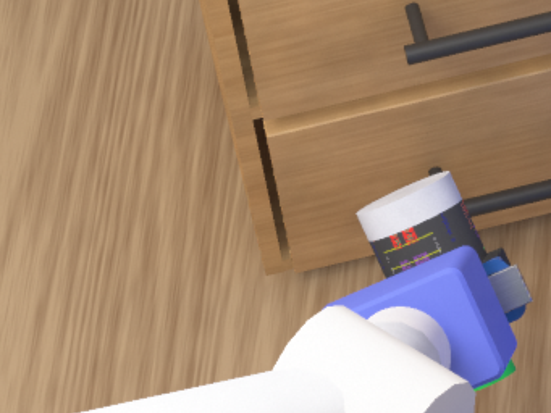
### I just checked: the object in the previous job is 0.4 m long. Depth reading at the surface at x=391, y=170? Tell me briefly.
The depth of the surface at x=391, y=170 is 2.09 m.

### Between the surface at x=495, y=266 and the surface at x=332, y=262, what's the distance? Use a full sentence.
The vector from the surface at x=495, y=266 to the surface at x=332, y=262 has a length of 0.41 m.

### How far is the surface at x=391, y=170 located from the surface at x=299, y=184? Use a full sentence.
The direct distance between the surface at x=391, y=170 and the surface at x=299, y=184 works out to 0.05 m.

